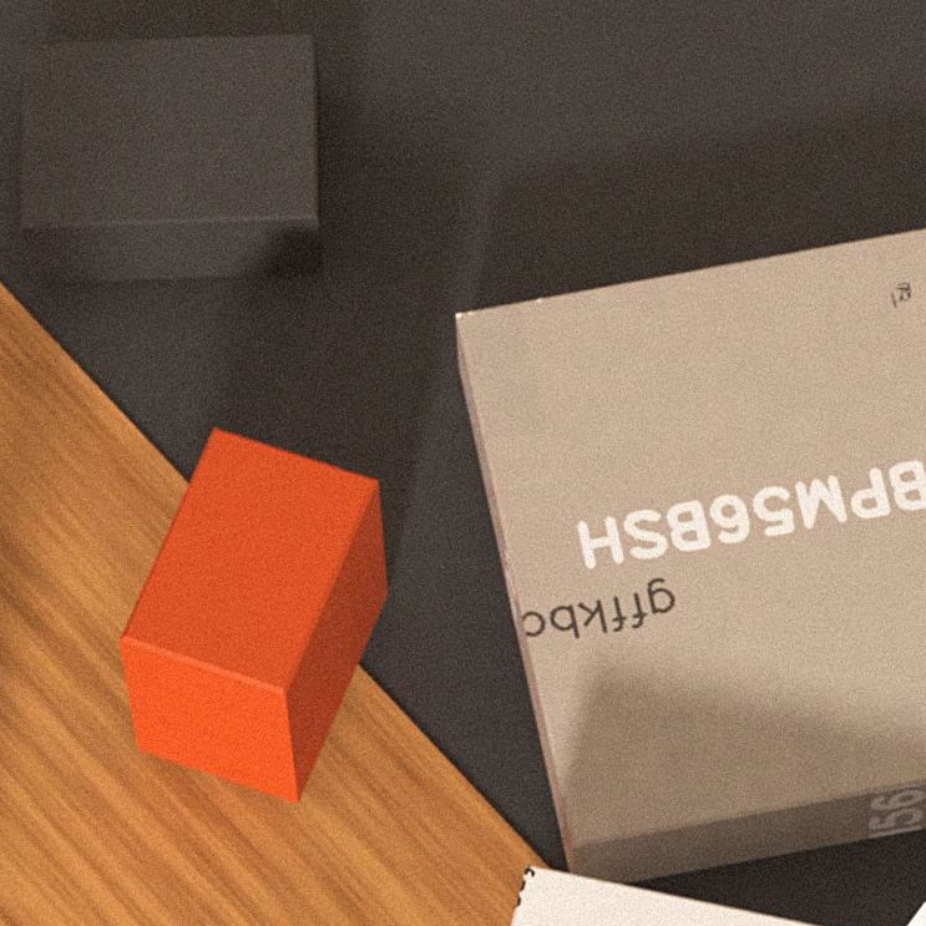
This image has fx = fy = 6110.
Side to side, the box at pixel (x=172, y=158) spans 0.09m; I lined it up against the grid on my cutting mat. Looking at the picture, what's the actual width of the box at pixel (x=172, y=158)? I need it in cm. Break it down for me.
Real size ≈ 9.0 cm (your figure)
There's nothing to calculate: the width is 9.0 cm.
